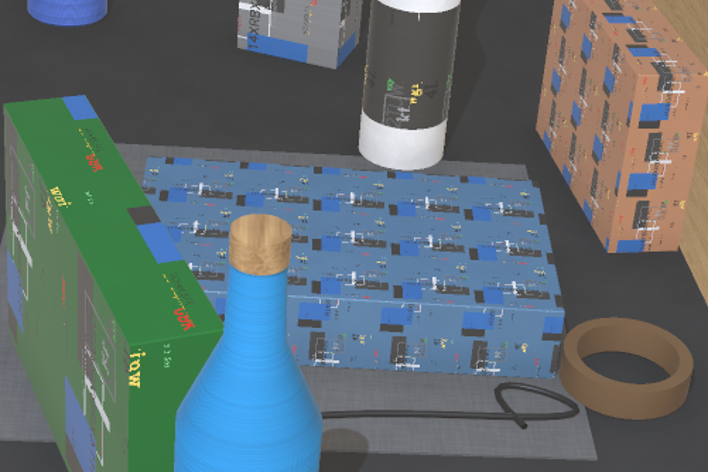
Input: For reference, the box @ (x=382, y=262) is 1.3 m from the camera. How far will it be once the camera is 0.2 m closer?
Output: 1.1 m.
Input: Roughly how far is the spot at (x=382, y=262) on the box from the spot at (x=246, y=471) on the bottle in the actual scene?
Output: 0.43 m.
